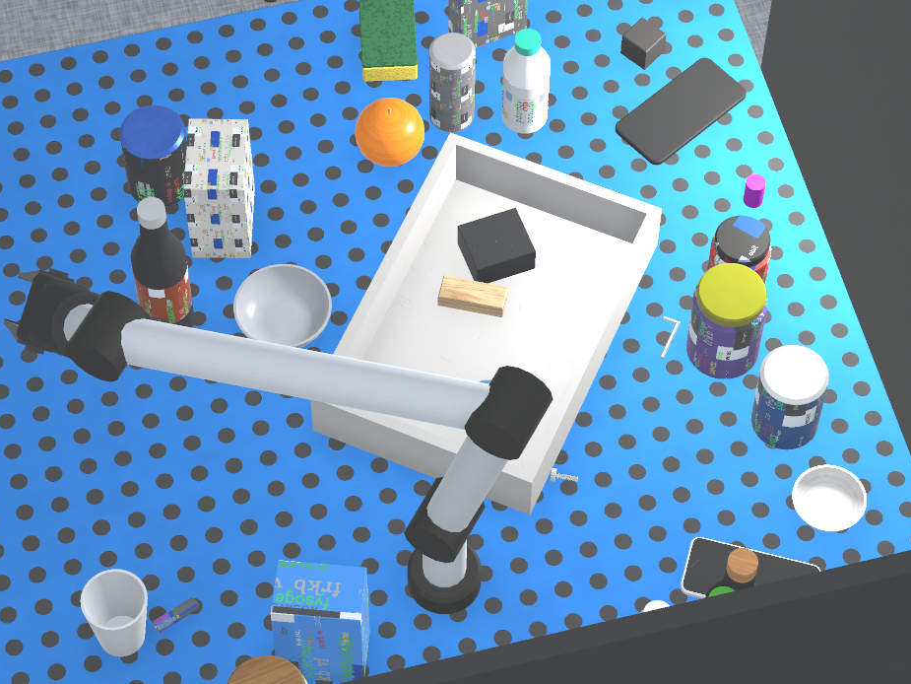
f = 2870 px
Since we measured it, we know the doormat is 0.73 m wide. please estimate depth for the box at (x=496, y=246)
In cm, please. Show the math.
Real size ~ 7.8 cm
Edges: (464, 257), (528, 236)
Apparent size = sqrt((528 - 464)**2 + (257 - 236)**2) = 67 px
Depth = focal length * real size / apparent size = 2870 * 7.8 / 67 = 334.1 cm
